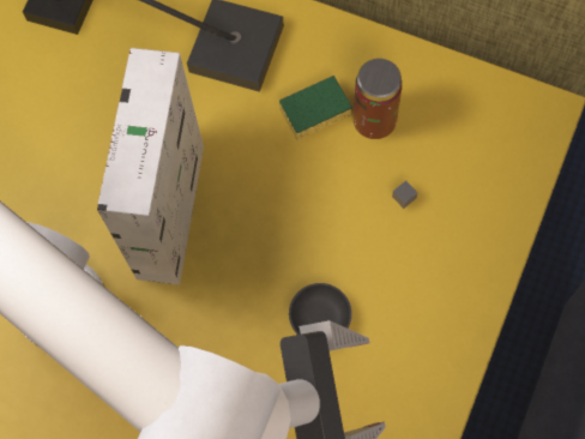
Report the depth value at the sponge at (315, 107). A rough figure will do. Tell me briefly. Estimated at 1.48 m.
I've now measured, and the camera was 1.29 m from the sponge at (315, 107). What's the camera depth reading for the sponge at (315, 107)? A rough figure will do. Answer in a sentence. The camera is 1.29 m from the sponge at (315, 107).
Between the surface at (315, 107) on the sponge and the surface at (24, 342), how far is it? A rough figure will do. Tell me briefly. 0.44 m
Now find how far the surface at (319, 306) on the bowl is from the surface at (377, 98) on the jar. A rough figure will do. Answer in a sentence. I get 0.25 m.
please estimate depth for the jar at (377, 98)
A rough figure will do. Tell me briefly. 1.2 m from the camera.
